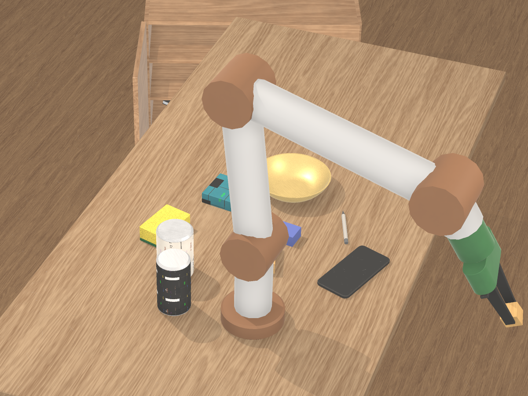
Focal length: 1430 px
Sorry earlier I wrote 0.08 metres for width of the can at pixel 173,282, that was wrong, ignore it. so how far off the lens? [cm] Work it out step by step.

Physical span ~ 6.5 cm
Edge pixels: (156, 282), (190, 282)
Apparent span = 190 - 156 = 34 px
Distance = focal length * physical span / apparent span = 1430 * 6.5 / 34 = 273.4 cm
